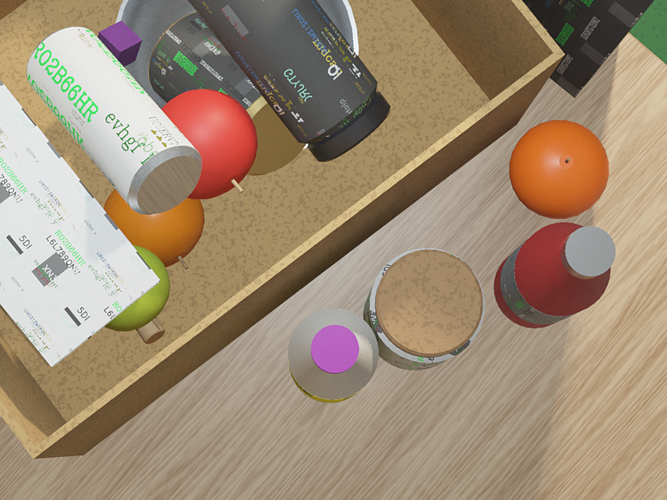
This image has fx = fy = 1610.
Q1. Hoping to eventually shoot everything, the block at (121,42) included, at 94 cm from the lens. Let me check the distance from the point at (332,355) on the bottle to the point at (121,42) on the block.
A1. 28 cm

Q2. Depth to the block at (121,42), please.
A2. 111.5 cm

